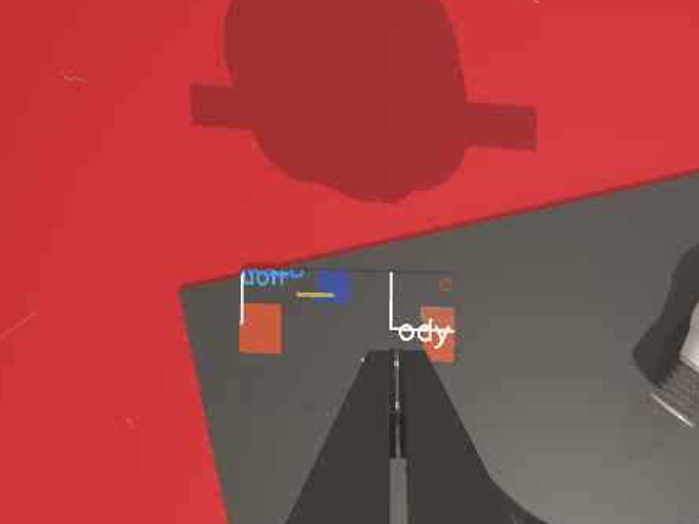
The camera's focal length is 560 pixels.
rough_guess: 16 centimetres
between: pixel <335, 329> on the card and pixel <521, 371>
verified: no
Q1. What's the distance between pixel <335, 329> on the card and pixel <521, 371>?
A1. roughly 7.3 centimetres

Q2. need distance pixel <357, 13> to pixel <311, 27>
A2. roughly 1.9 centimetres

